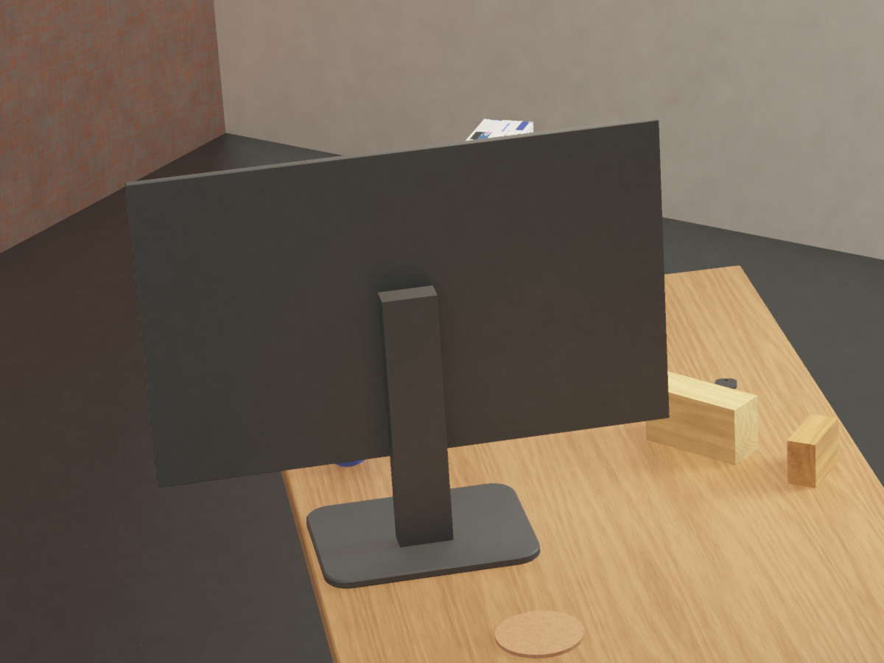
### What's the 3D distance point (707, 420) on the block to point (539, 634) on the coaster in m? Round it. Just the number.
0.4

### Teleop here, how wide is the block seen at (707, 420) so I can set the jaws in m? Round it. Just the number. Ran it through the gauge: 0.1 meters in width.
0.1

